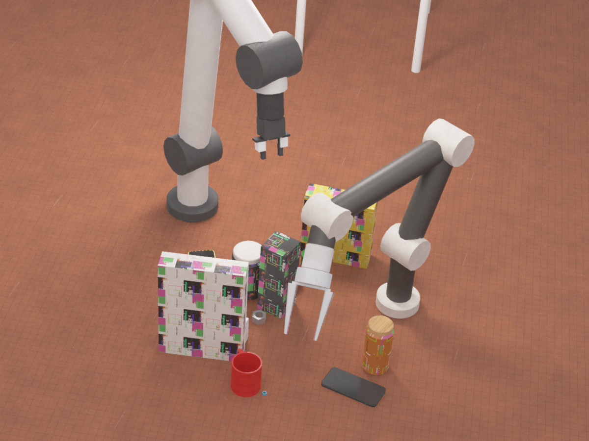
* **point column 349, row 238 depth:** 3.39 m
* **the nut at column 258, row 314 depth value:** 3.27 m
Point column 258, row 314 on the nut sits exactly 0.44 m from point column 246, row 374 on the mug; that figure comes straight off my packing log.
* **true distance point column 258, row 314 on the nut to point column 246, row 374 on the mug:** 0.44 m
